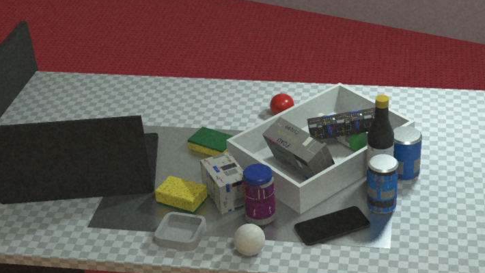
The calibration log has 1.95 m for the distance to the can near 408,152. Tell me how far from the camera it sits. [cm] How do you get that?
Distance ≈ 195.0 cm, as given
So the depth is 195.0 cm.
